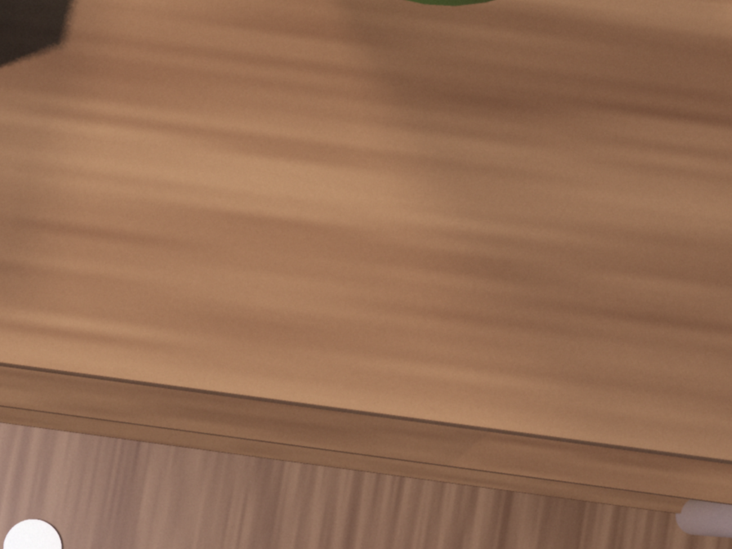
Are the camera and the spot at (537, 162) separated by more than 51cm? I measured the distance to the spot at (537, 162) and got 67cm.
yes

